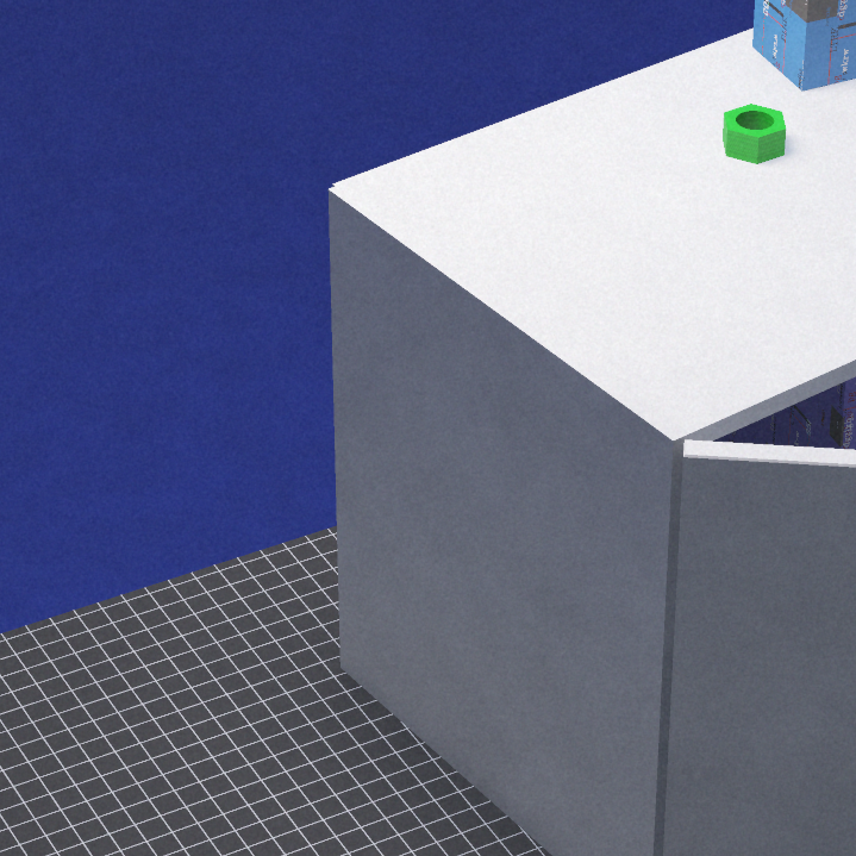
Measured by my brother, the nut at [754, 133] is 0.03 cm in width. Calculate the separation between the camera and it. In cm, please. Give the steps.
0.03 cm can't be right, so I'll go by the picture.
True size: about 3.3 cm
Opposite edges: (723, 133), (785, 133)
Size in the image = 785 - 723 = 62 px
Focal length: about 3310 px
Distance from the camera = focal length * true size / size in the image = 3310 * 3.3 / 62 = 176.2 cm
